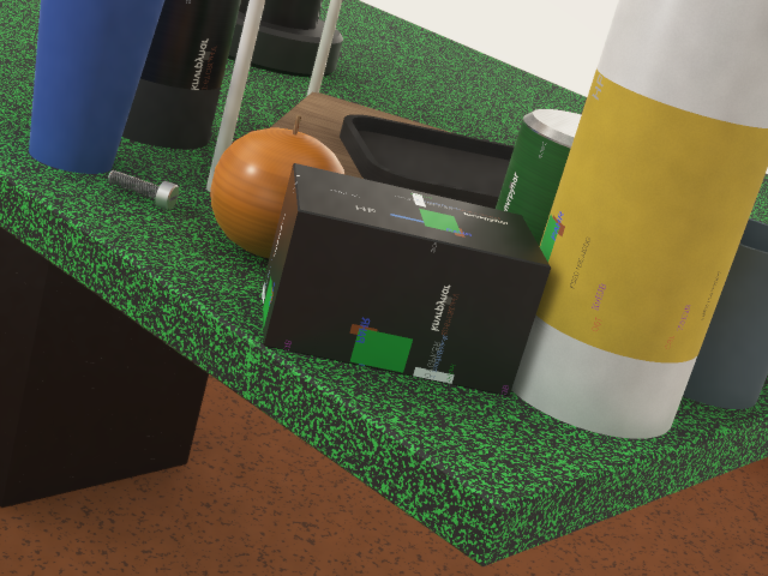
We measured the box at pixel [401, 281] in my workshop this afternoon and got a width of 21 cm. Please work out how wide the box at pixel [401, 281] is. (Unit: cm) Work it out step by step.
Actual size = 21.0 cm (given)
Answer: 21.0 cm
